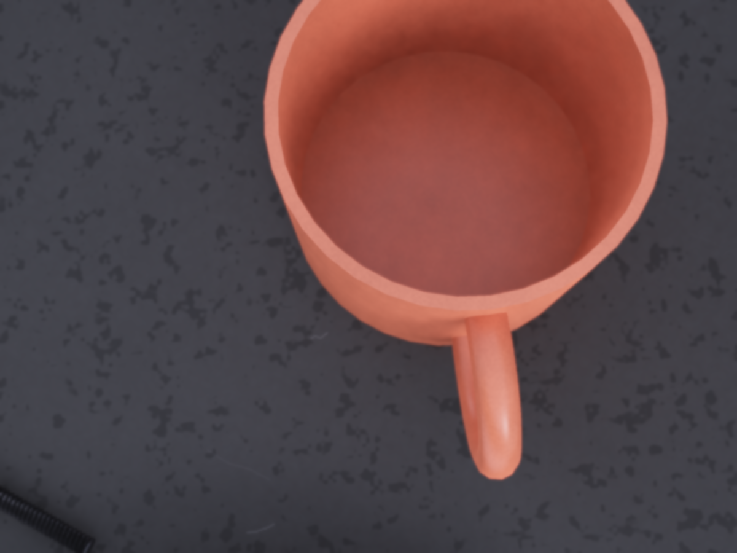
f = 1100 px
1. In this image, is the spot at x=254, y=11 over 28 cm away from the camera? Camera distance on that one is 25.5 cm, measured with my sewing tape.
no
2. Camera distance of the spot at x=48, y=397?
about 24.1 cm
